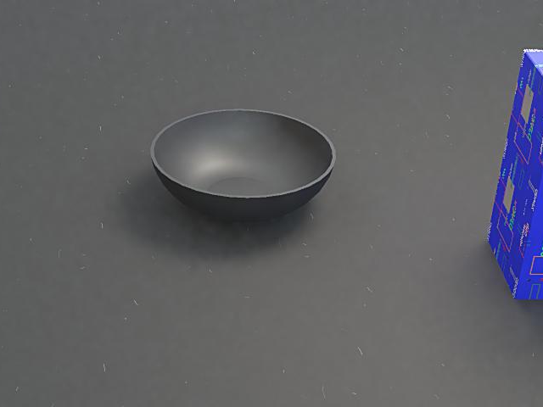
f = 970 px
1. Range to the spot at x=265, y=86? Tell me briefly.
109.6 cm or so.
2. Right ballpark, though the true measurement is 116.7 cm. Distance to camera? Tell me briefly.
Using the given value, 116.7 cm.
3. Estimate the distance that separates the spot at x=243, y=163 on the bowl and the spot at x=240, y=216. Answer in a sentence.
It comes to 13.2 cm.
